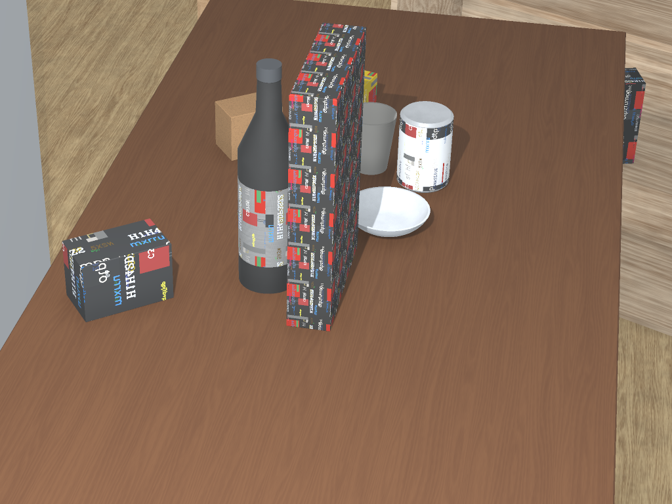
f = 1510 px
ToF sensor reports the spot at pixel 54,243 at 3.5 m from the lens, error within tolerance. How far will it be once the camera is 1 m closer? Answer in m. 2.5 m
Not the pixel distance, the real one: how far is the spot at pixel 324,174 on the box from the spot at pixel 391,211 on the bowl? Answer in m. 0.36 m
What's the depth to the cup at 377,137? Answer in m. 2.13 m
